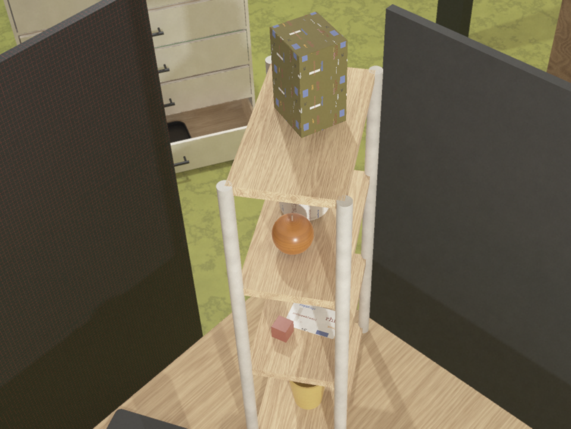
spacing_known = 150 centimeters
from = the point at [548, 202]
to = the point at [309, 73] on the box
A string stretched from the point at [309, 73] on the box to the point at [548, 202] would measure 150 centimeters.
